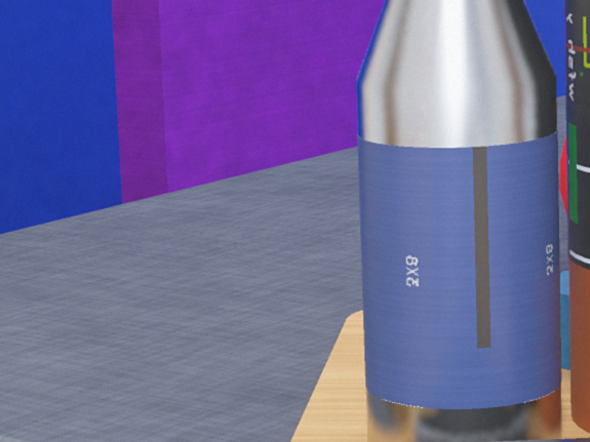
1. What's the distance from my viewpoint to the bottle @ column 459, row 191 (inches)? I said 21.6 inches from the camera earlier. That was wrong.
19 inches
